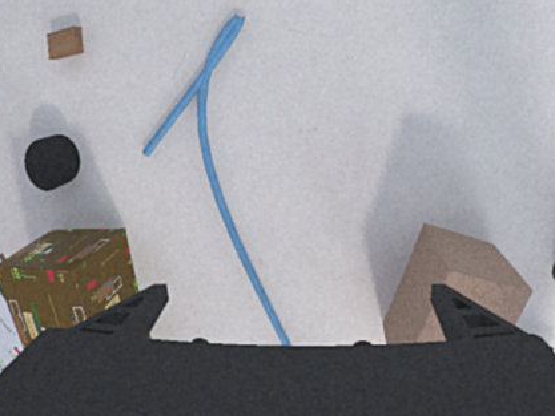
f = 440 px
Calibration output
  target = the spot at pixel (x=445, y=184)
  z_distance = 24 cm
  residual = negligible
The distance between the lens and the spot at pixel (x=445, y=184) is 24 cm.
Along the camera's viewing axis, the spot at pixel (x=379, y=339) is 27.7 cm out.
